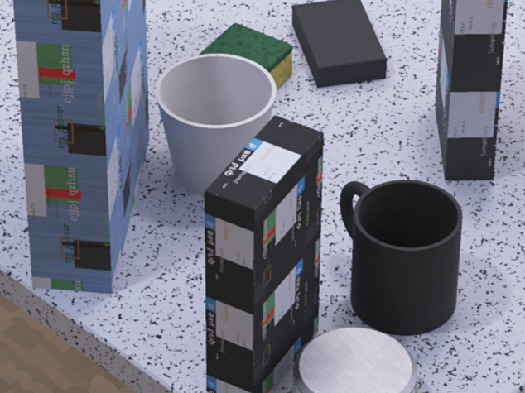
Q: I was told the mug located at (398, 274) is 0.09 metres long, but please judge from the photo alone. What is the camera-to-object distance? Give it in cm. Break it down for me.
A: True span ≈ 11.1 cm
Opposite edges: (401, 179), (401, 335)
Span in the image = 335 − 179 = 156 px
Focal length ≈ 2590 px
Distance = focal length × true span ÷ span in the image = 2590 × 11.1 ÷ 156 = 184.3 cm
